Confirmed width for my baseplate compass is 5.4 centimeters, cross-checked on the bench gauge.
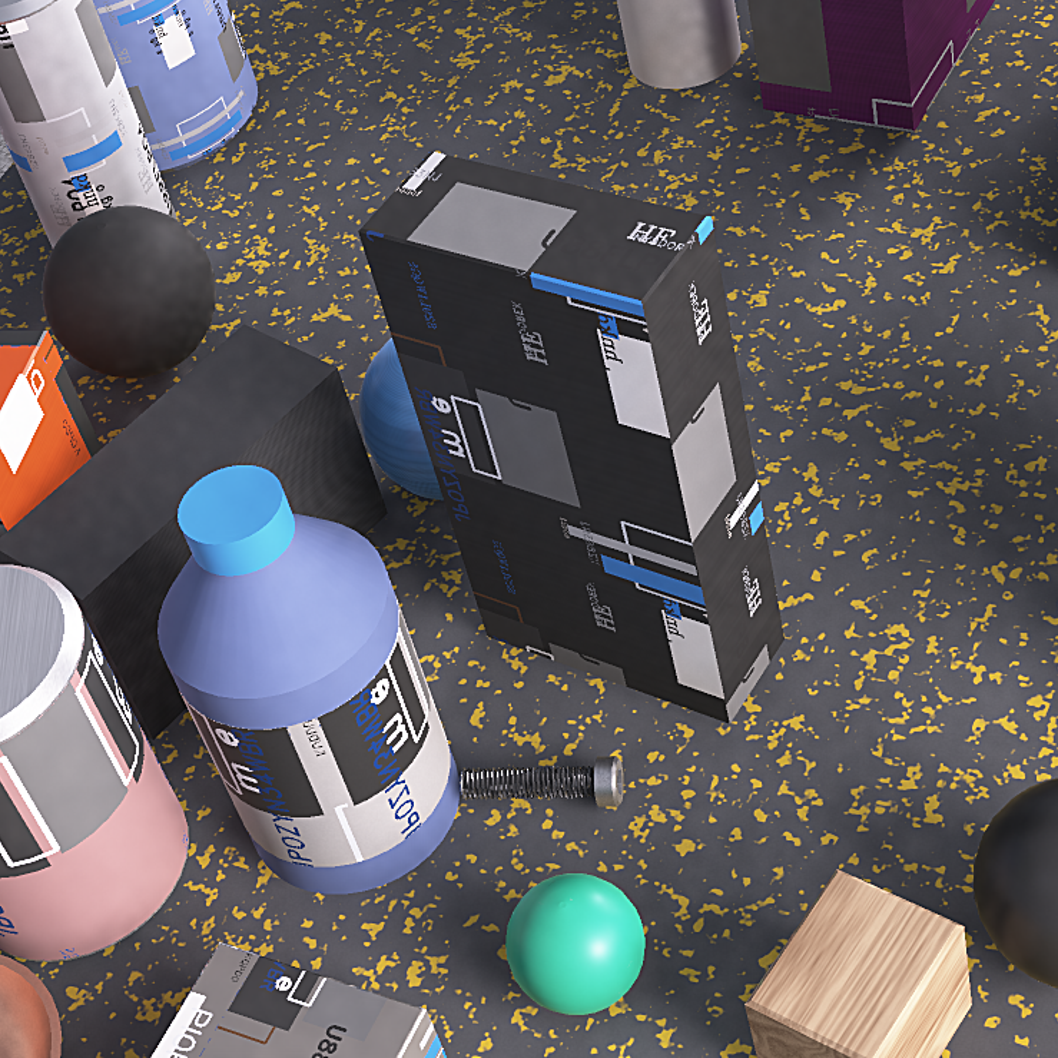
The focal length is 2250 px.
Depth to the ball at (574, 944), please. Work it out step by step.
Actual size ≈ 3.9 cm
Endpoints: (525, 894), (623, 992)
Apparent size = √((623 − 525)² + (992 − 894)²) = 139 px
Depth = focal length × actual size ÷ apparent size = 2250 × 3.9 ÷ 139 = 63.1 cm
